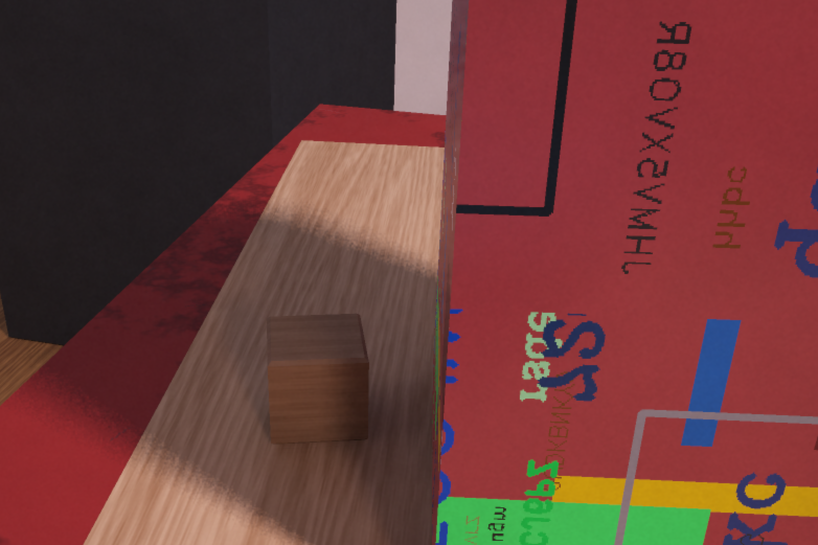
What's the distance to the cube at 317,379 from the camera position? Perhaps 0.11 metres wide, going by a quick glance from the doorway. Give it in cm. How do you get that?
Physical size ≈ 2.1 cm
Edge pixels: (268, 380), (368, 376)
Size in the image = √((368 − 268)² + (380 − 376)²) = 100 px
Focal length ≈ 990 px
Depth = focal length × physical size ÷ size in the image = 990 × 2.1 ÷ 100 = 20.8 cm
